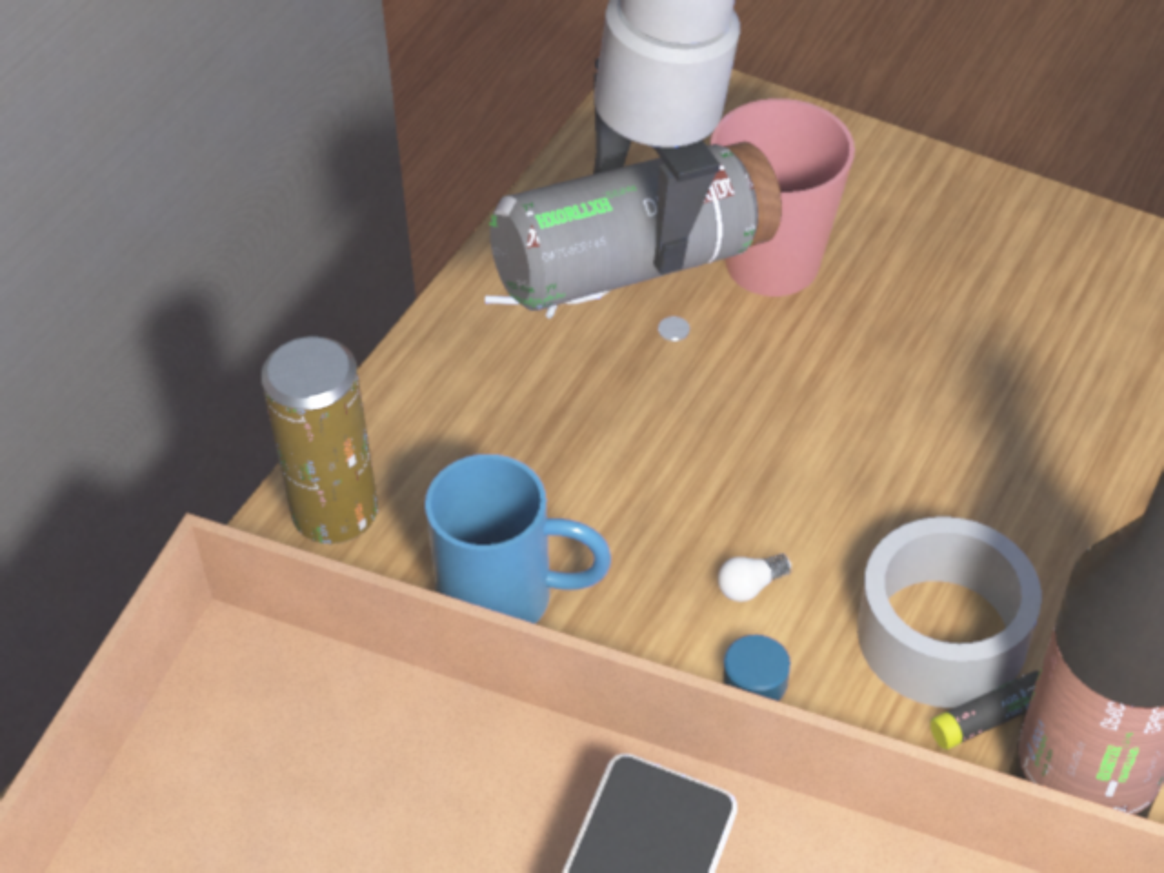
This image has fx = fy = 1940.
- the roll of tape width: 9cm
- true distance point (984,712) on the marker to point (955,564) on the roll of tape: 10cm
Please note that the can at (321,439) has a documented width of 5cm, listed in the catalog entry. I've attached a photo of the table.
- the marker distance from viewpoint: 104cm
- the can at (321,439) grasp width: 5cm
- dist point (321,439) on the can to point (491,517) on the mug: 11cm
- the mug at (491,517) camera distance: 111cm
